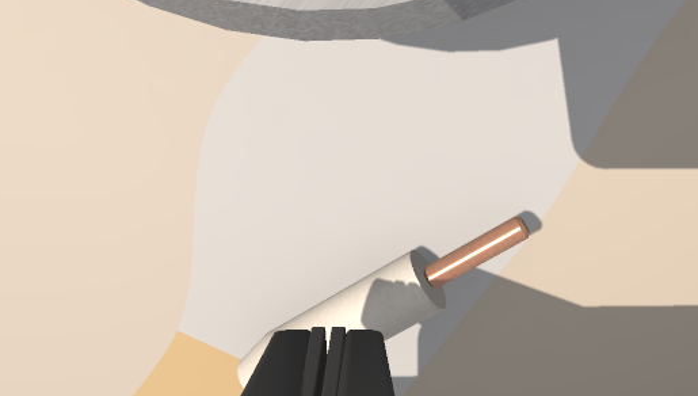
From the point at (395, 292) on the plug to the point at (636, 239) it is 4 cm.
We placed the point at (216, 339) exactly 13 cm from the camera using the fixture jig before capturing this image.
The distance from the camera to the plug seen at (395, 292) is 11 cm.
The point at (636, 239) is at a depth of 12 cm.
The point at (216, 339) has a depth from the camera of 13 cm.
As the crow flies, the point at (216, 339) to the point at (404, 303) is 4 cm.
